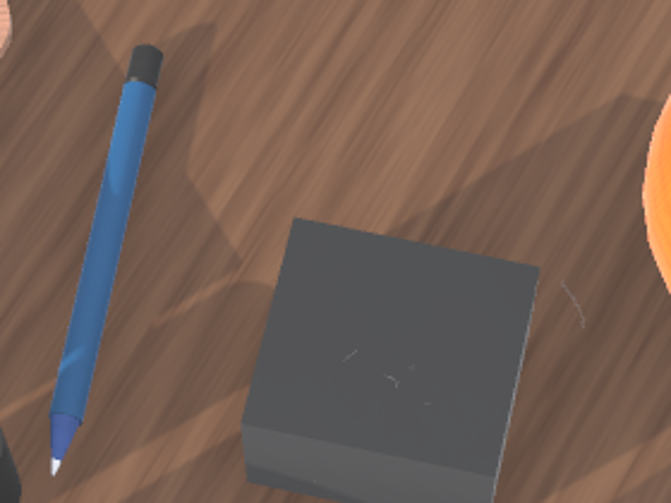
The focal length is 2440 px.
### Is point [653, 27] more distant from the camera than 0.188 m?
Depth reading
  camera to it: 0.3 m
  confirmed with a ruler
yes

